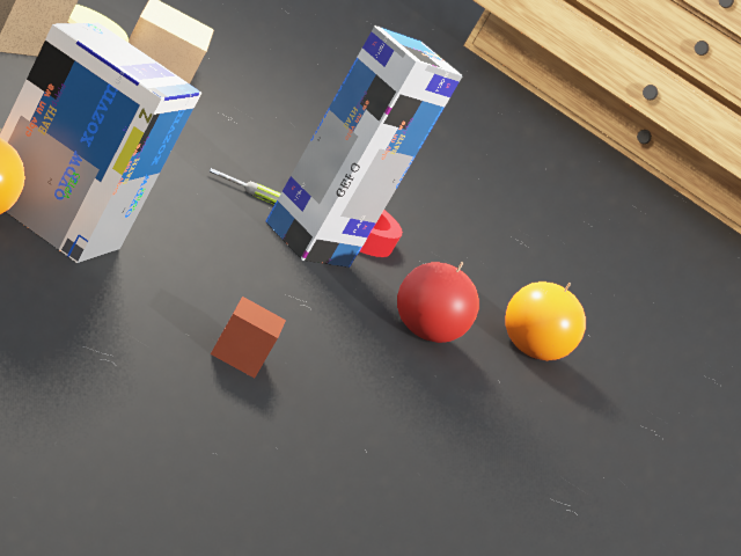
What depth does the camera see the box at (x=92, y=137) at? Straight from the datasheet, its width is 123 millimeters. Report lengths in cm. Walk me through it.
Physical size ≈ 12.3 cm, as given
Edges: (14, 104), (156, 179)
Size in pixels = √((156 − 14)² + (179 − 104)²) = 161 px
Focal length ≈ 1430 px
Depth = focal length × physical size / size in pixels = 1430 × 12.3 / 161 = 109.2 cm
